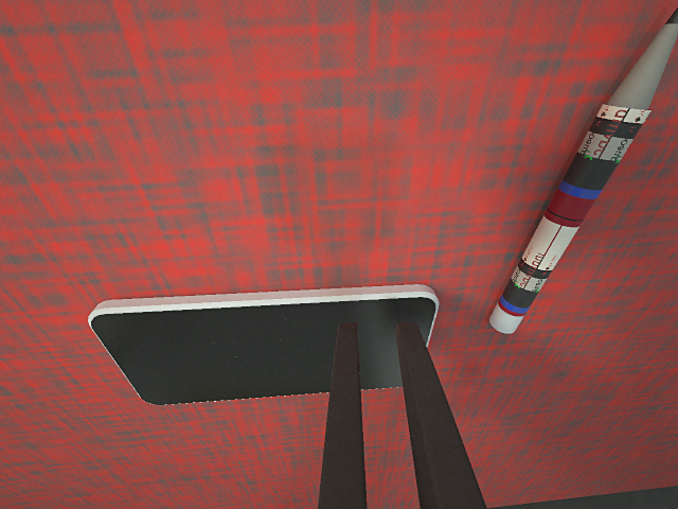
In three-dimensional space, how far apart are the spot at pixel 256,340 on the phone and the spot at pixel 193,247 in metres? 0.053 meters
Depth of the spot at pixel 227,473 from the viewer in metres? 0.242 meters
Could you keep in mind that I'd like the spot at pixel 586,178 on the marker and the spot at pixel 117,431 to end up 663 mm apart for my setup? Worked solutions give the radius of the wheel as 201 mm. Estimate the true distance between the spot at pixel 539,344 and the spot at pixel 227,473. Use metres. 0.257 meters
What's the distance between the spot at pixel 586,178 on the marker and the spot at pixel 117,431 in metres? 0.286 meters
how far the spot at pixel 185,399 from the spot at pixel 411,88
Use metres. 0.185 meters
